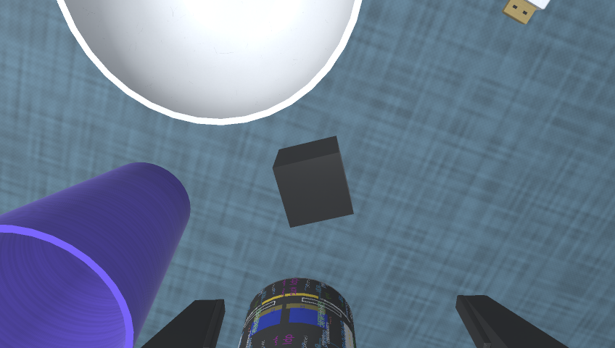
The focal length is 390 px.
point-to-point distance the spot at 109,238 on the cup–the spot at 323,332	0.124m
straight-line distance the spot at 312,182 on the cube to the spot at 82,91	0.145m
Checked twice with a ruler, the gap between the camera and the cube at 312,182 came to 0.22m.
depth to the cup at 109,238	0.166m
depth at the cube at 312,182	0.22m
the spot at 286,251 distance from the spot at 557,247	0.188m
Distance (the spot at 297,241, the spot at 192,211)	0.076m
